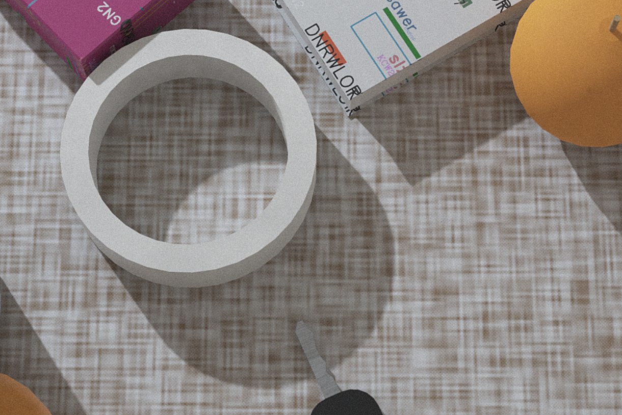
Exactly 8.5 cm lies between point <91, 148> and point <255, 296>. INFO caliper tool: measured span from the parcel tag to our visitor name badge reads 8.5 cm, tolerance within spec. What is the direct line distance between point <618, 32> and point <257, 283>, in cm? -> Approx. 16.5 cm
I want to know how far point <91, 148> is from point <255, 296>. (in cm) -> 8.5 cm
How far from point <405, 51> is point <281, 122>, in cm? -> Approx. 5.6 cm
